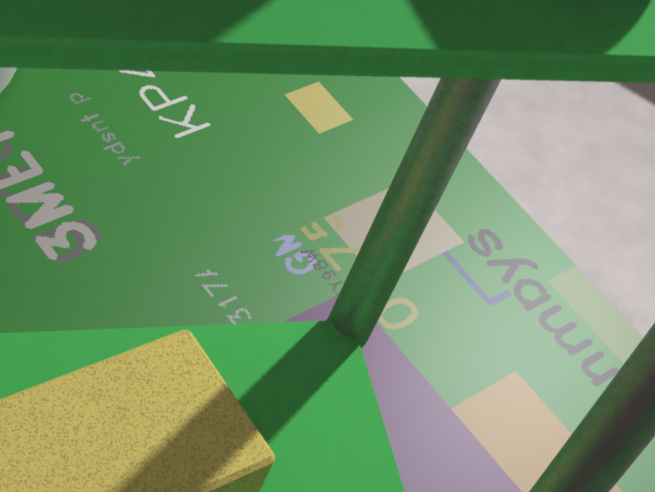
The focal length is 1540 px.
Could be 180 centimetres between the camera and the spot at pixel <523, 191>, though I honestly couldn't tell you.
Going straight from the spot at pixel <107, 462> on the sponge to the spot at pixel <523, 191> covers 145.2 centimetres.
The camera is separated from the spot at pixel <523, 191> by 197.1 centimetres.
